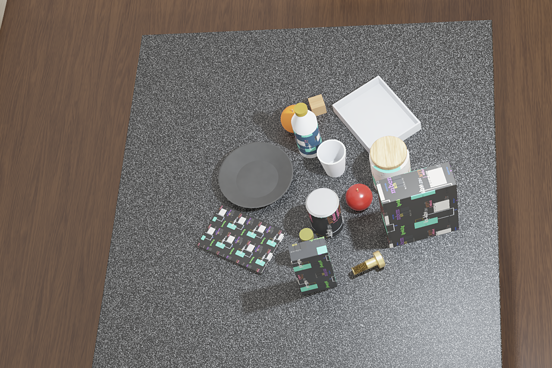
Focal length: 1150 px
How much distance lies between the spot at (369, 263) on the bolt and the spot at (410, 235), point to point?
0.4 feet.
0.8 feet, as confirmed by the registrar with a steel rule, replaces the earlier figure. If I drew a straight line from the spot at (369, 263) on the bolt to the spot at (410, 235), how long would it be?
0.8 feet.
